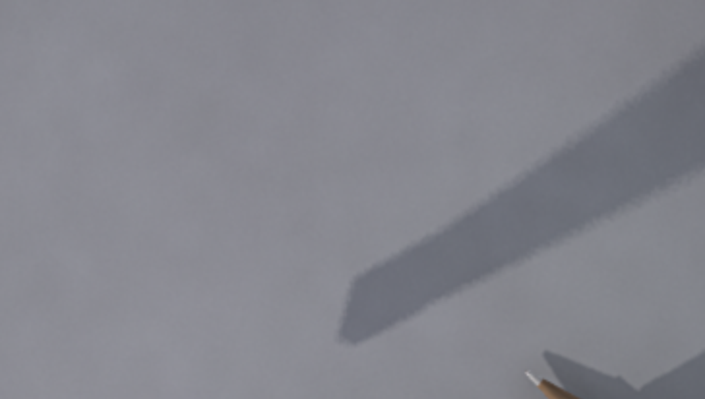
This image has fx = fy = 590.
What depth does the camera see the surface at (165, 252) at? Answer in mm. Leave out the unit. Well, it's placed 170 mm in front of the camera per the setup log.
170
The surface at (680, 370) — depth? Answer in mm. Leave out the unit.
133
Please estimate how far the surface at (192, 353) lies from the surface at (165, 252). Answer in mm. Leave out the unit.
31
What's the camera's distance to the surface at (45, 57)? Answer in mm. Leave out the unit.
191
